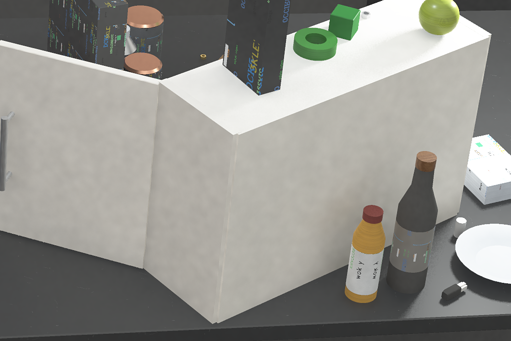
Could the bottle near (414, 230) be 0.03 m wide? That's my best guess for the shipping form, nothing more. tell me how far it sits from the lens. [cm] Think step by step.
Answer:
Actual size ≈ 5.9 cm
Opposite edges: (396, 218), (435, 225)
Size in pixels = √((435 − 396)² + (225 − 218)²) = 40 px
Focal length ≈ 2140 px
Distance = focal length × actual size ÷ size in pixels = 2140 × 5.9 ÷ 40 = 315.6 cm
